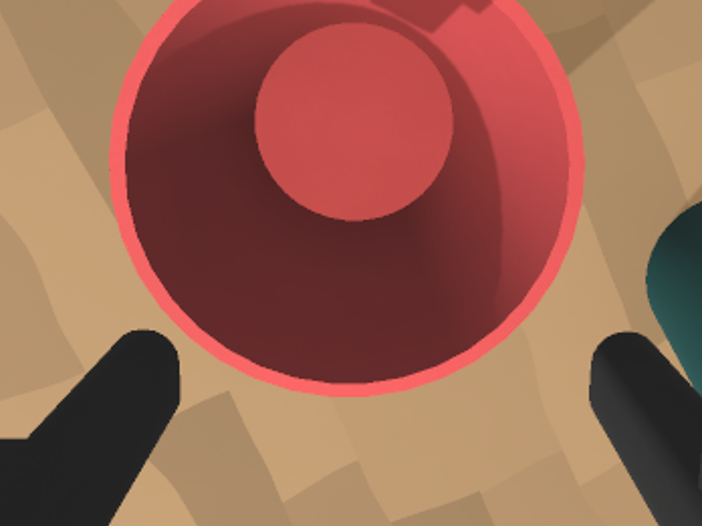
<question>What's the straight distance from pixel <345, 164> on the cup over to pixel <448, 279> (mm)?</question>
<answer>~62 millimeters.</answer>
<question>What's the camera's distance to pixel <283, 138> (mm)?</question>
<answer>~235 millimeters.</answer>
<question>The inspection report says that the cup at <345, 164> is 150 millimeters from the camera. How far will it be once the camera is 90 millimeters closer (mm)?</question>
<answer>60 millimeters.</answer>
